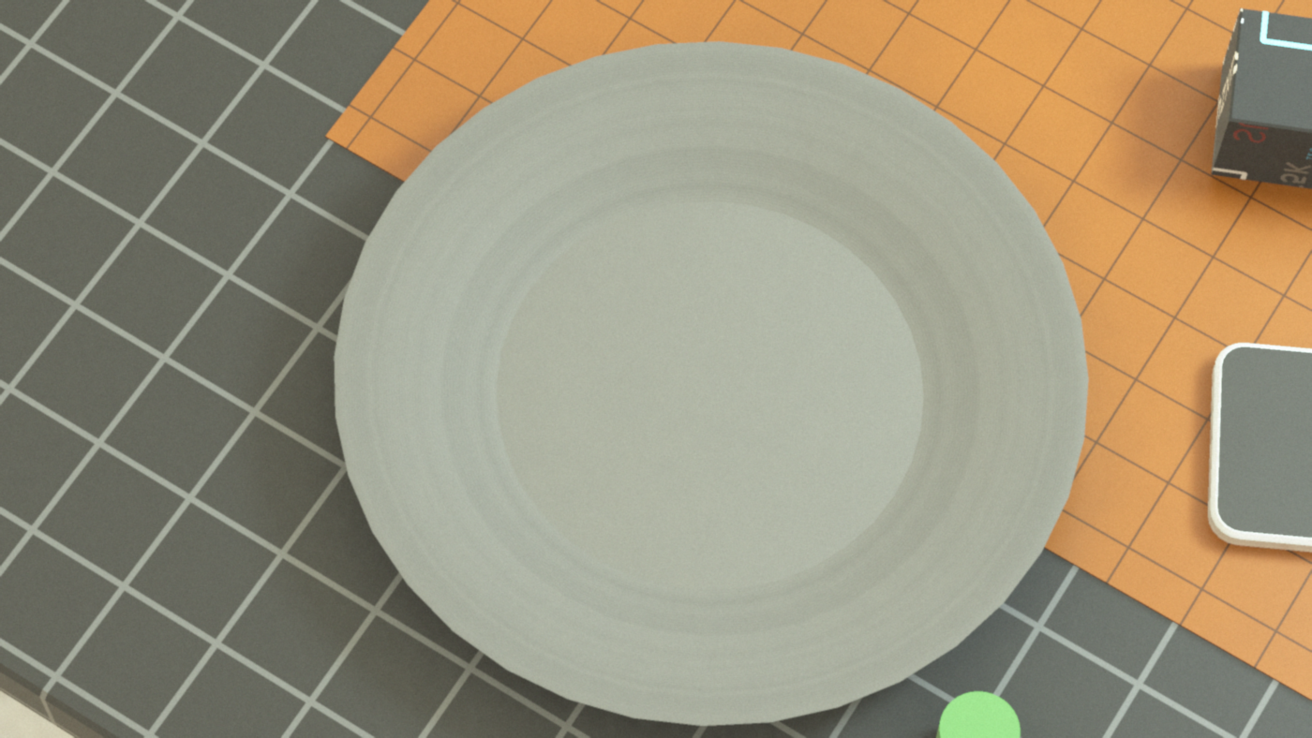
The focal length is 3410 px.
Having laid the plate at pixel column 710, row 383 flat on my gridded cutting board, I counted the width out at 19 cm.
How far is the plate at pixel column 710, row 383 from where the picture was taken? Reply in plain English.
87.8 cm.
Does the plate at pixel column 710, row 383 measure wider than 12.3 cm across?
yes
